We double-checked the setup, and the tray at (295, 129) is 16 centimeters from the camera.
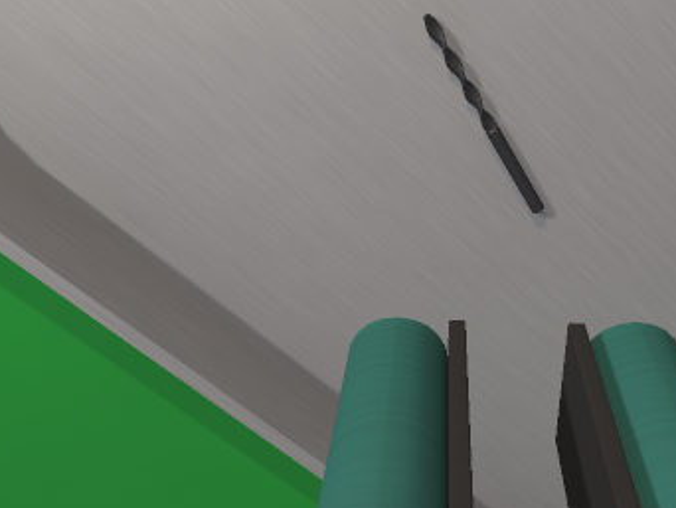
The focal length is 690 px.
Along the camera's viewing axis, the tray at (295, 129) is 16 centimeters out.
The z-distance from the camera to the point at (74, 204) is 18 centimeters.
